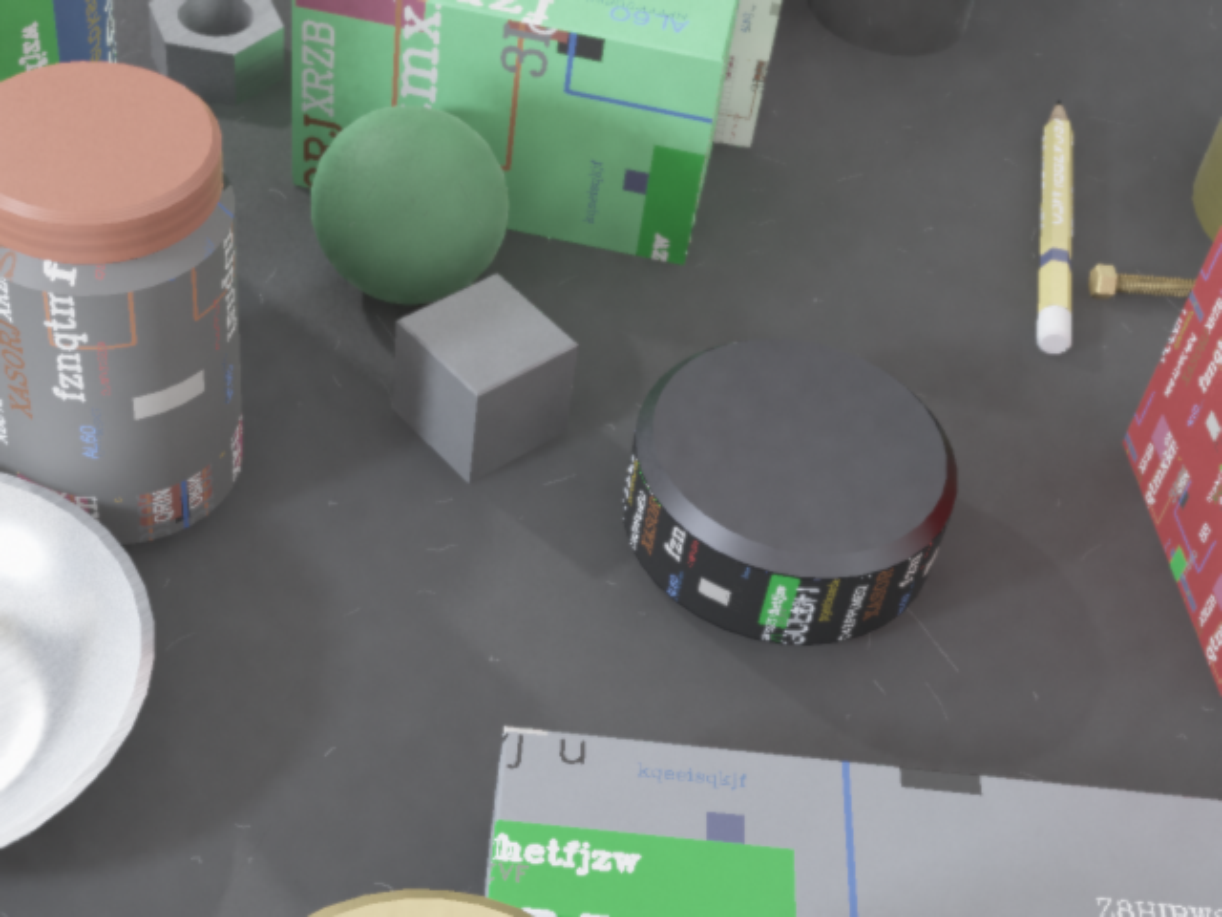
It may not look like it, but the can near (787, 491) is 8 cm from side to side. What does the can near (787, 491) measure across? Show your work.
True size = 8.0 cm (given)
Answer: 8.0 cm
